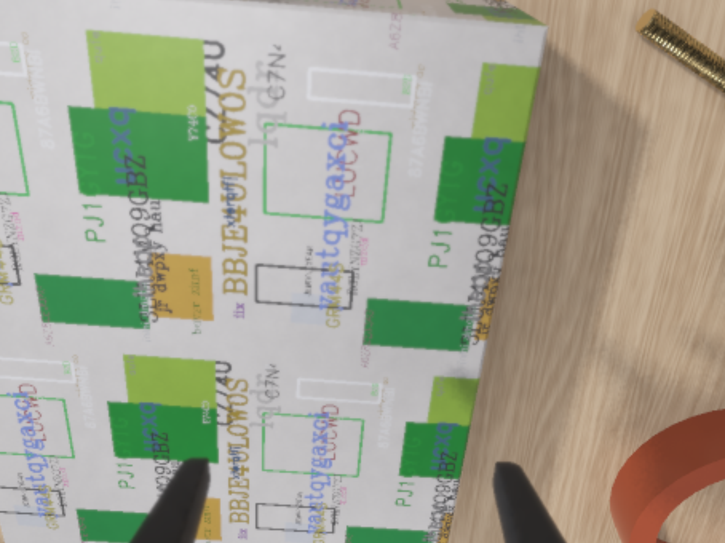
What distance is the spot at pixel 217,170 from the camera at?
Approx. 124 mm
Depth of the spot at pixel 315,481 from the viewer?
Approx. 165 mm
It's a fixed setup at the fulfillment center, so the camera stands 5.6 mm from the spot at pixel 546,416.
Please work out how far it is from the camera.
Roughly 270 mm. The 5.6 mm figure must have the wrong number or unit.
